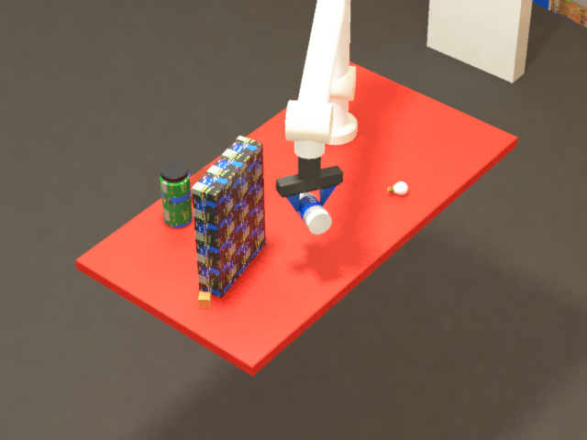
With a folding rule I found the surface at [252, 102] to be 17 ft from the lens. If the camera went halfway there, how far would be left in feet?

Going by the figure you gave, it's 8.5 ft.

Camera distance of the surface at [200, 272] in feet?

The camera is 10.3 ft from the surface at [200, 272].

